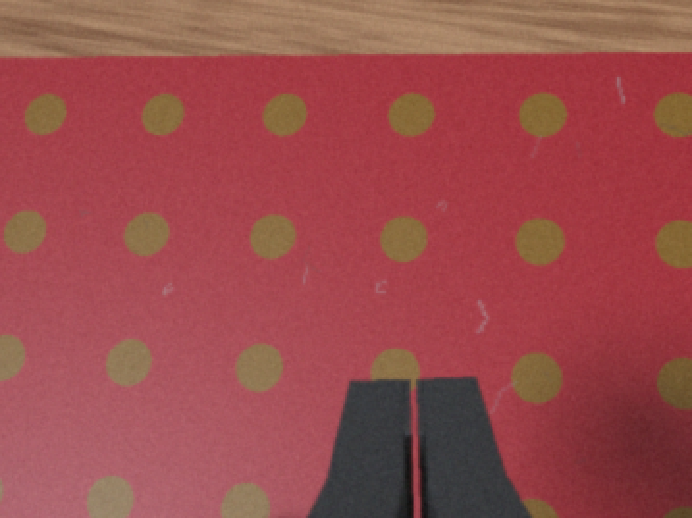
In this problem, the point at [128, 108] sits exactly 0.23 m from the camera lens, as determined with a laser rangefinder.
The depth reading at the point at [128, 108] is 0.23 m.
